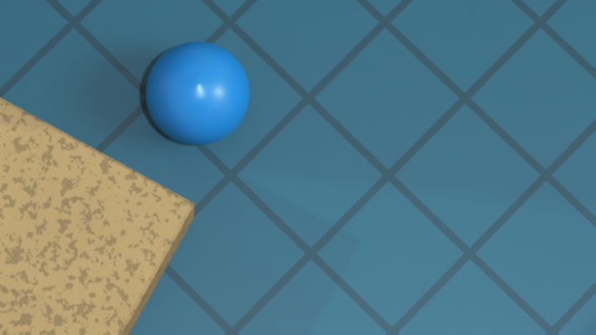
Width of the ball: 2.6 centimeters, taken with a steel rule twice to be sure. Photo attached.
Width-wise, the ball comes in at 2.6 centimeters.
